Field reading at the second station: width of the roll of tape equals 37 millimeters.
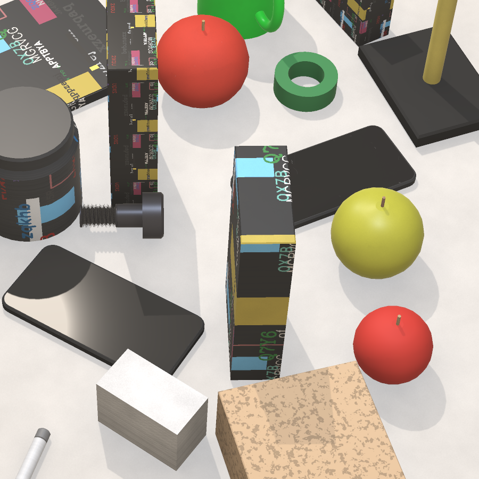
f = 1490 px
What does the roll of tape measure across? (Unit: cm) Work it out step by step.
Actual size = 3.7 cm (as stated)
So the width is 3.7 cm.
